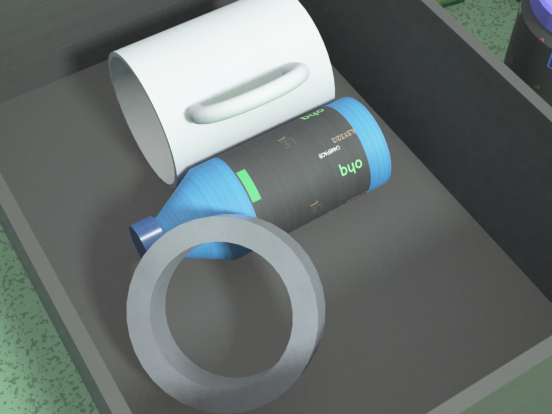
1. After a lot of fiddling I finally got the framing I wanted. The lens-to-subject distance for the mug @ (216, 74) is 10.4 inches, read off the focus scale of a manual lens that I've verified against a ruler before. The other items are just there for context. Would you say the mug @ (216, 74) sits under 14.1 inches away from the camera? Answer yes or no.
yes
